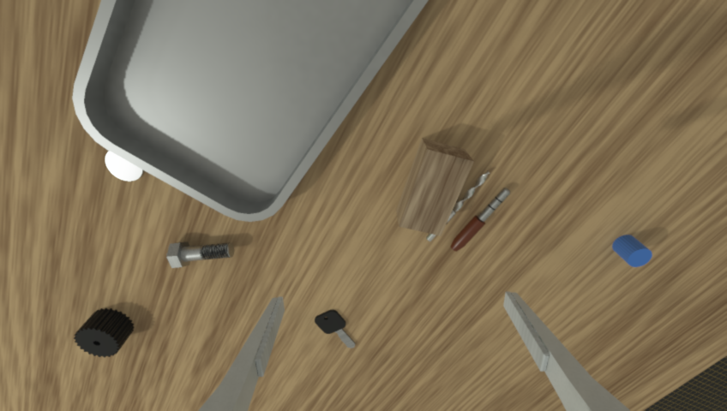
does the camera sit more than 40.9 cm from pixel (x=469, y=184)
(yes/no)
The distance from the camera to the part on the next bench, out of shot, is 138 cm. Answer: no
